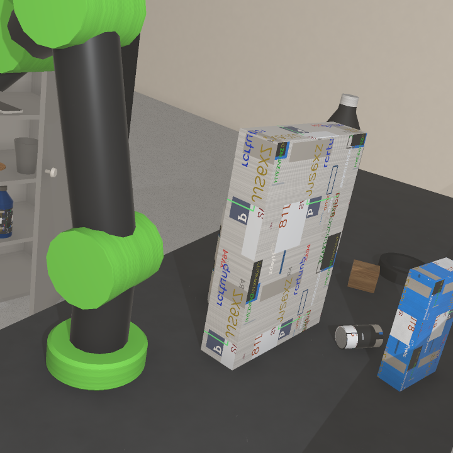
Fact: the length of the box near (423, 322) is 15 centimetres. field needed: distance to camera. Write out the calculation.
Physical span ≈ 15.0 cm (as stated)
Endpoints: (398, 390), (444, 258)
Apparent span = √((444 − 398)² + (390 − 258)²) = 140 px
Focal length ≈ 590 px
Depth = focal length × physical span / apparent span = 590 × 15.0 / 140 = 63.2 cm
